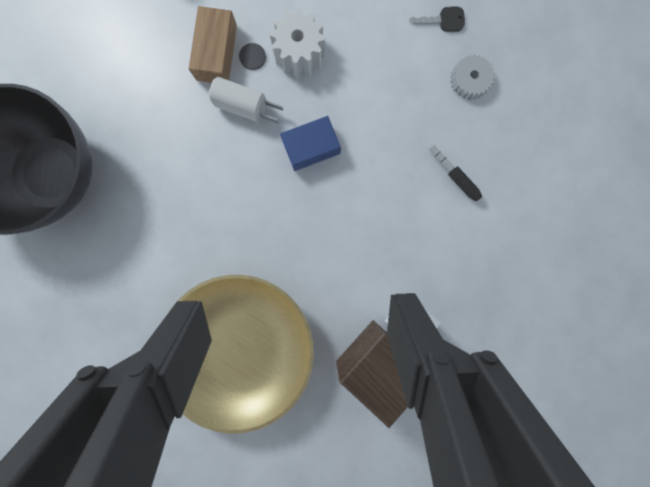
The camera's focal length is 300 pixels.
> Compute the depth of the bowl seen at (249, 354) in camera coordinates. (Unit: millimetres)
Looks like 275 mm.
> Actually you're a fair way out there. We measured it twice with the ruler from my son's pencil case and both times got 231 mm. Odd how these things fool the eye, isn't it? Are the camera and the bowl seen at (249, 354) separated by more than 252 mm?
No.
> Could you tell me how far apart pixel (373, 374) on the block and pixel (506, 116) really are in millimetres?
226 mm
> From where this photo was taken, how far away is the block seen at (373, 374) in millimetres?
Depth: 193 mm.
